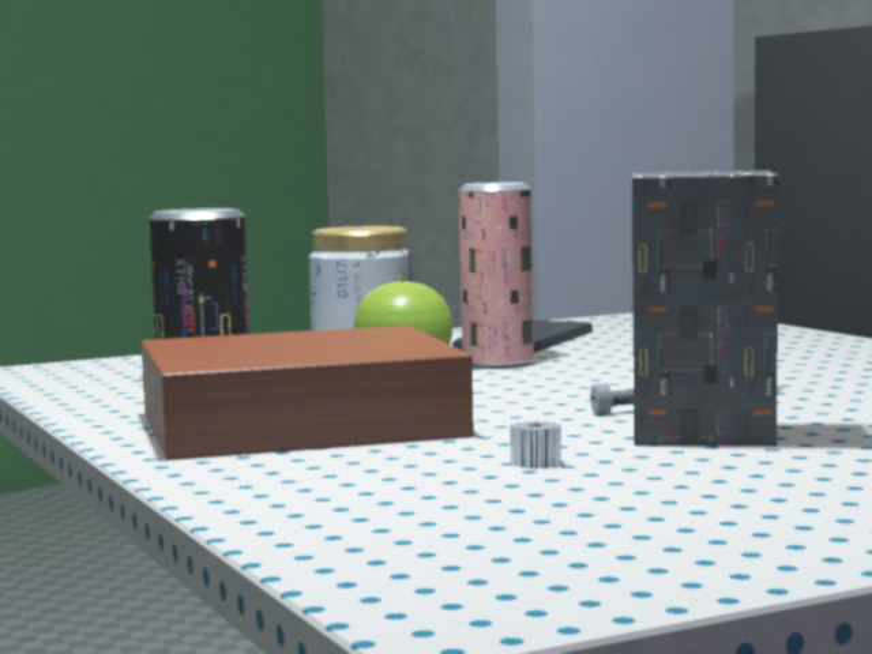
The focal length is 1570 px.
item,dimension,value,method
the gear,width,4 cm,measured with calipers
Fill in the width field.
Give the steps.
Real size ≈ 4.0 cm (your figure)
Answer: 4.0 cm
